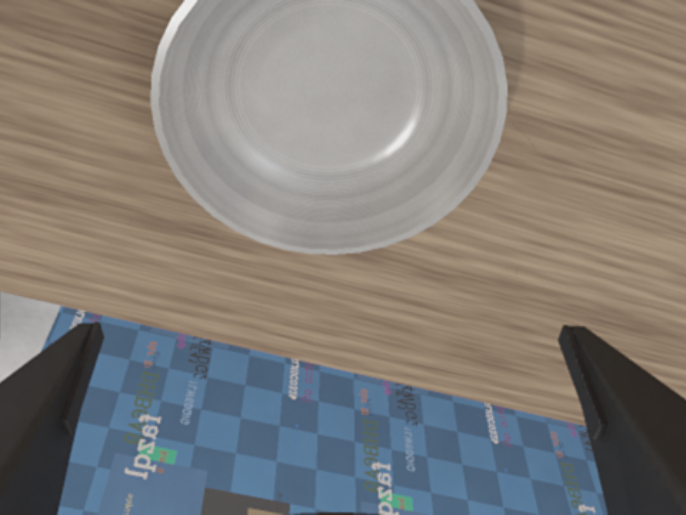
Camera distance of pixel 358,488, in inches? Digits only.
28.8
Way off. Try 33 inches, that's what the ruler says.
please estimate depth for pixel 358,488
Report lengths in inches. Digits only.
33
